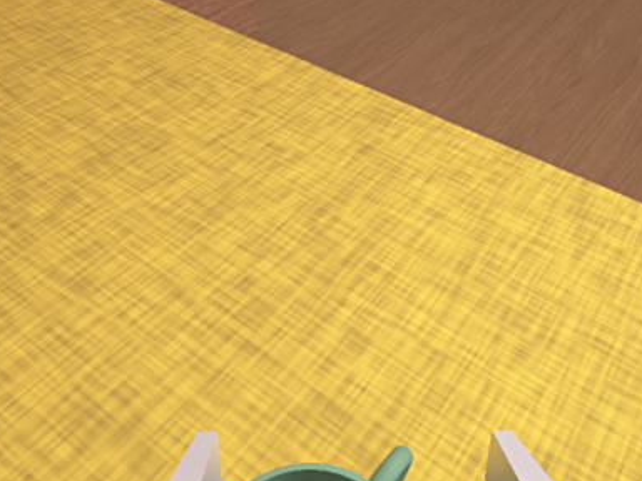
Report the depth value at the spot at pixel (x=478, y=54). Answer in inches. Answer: 100.7
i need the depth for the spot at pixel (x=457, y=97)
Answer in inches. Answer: 90.4
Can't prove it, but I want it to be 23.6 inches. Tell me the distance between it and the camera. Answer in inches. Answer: 90.4
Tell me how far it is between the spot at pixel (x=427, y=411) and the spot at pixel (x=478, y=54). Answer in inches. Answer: 98.5
